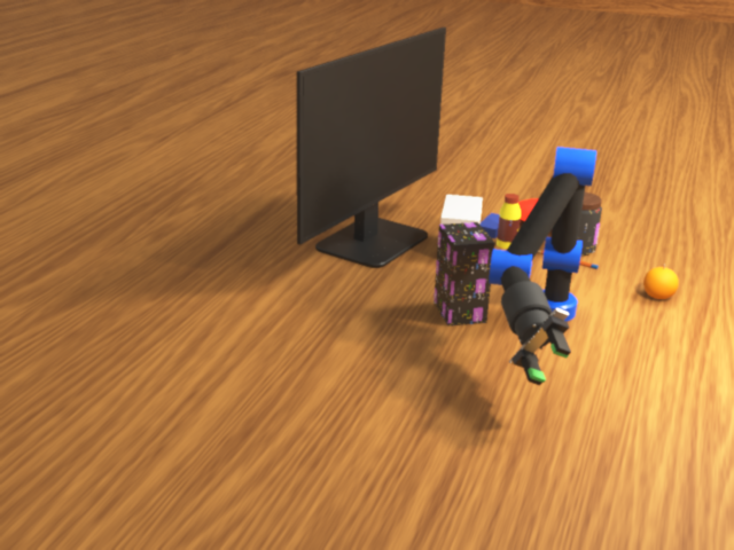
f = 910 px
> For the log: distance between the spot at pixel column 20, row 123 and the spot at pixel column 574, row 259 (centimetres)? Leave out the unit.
178
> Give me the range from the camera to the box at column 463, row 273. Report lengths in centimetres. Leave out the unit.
159
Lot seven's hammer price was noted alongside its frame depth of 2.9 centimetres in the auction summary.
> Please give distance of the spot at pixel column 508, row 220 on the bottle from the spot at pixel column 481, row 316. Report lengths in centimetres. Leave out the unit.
35
